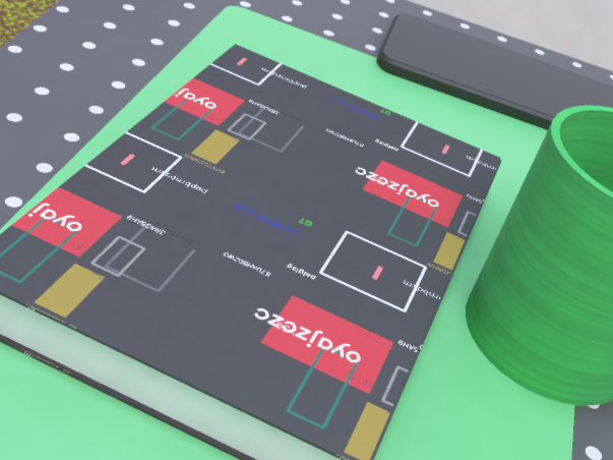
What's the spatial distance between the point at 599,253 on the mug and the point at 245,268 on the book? 0.114 m
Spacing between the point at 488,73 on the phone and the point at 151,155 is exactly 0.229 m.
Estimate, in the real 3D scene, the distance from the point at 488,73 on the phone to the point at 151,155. 0.229 m
